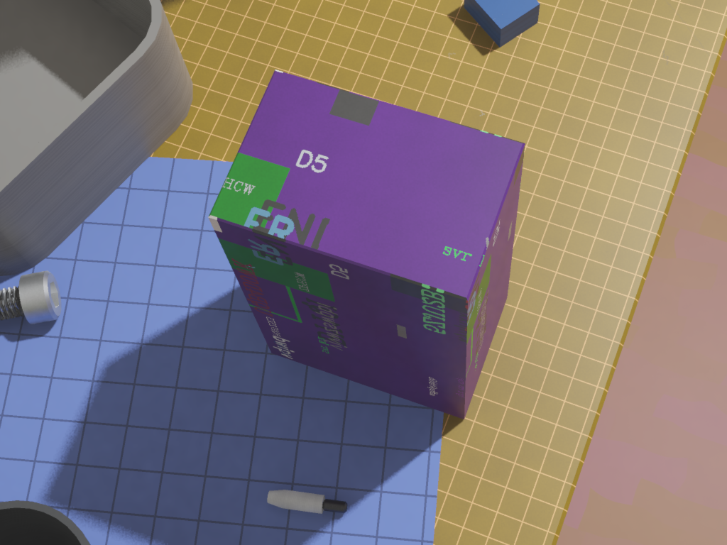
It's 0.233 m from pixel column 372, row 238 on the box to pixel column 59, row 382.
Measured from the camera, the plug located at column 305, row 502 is 0.553 m away.
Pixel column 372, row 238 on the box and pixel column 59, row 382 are 0.233 m apart.
